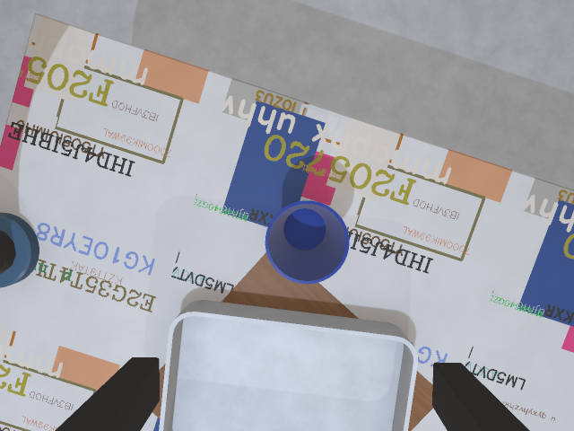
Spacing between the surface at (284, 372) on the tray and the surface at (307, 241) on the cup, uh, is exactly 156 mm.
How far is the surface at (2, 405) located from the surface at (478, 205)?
608 mm

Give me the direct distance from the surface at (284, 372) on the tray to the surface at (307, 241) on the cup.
156 mm

